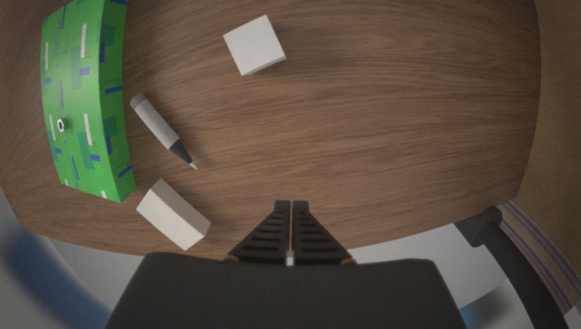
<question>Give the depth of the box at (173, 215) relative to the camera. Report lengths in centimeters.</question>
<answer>Close to 21.9 centimeters.</answer>
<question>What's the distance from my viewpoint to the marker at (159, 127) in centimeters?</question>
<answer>18.5 centimeters.</answer>
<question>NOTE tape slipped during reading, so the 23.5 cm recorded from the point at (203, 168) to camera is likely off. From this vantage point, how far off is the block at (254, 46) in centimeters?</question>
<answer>Around 13.9 centimeters.</answer>
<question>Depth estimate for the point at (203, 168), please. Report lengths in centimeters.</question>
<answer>The camera is 22.3 centimeters from the point at (203, 168).</answer>
